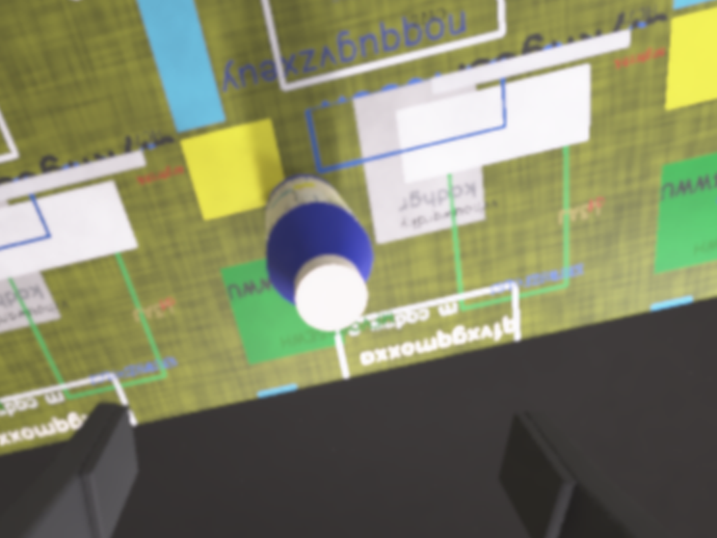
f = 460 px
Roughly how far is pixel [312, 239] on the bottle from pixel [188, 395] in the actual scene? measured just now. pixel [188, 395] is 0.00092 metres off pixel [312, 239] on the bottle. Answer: About 0.242 metres, going by the photo. Is 0.00092 metres a typo?
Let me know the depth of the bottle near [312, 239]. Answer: Approximately 0.216 metres
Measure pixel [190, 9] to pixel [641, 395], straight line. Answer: Approximately 1.651 metres
